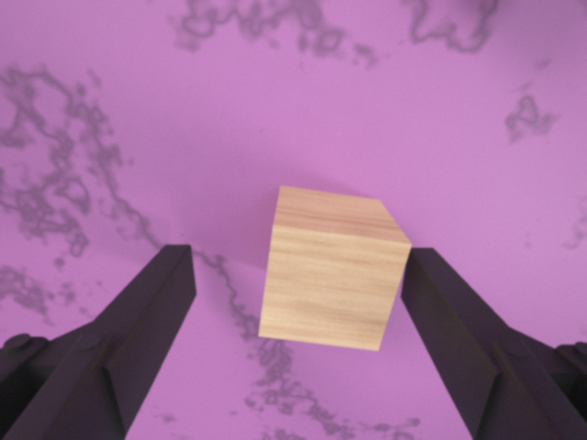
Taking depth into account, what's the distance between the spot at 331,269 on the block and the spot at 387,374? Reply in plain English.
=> A straight line from the spot at 331,269 on the block to the spot at 387,374 would be 9.6 cm long.
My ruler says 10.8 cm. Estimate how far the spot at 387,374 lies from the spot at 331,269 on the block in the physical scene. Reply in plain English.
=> A straight line from the spot at 331,269 on the block to the spot at 387,374 would be 10.8 cm long.
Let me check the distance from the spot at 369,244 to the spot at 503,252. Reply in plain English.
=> Measured in 3D, the distance from the spot at 369,244 to the spot at 503,252 is 8.8 cm.
